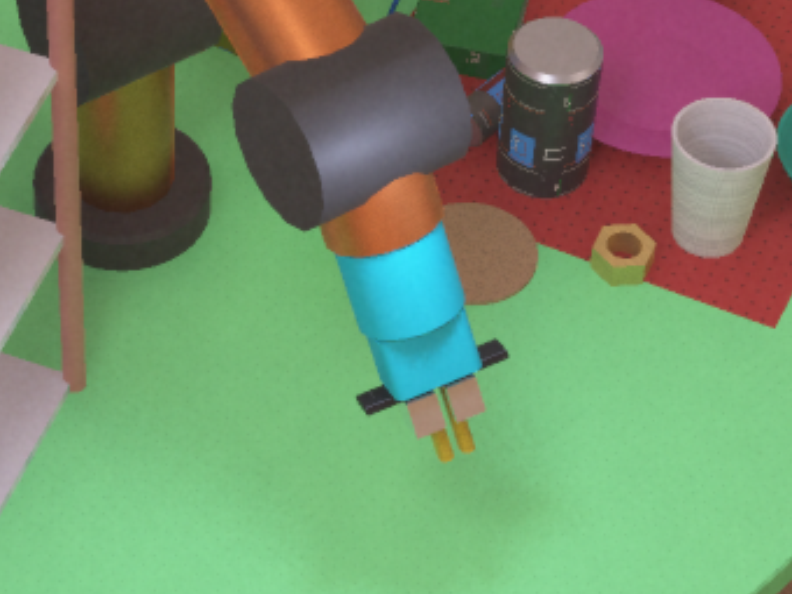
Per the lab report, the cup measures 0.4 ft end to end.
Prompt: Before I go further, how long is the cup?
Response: 0.4 ft

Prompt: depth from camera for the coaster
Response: 8.2 ft

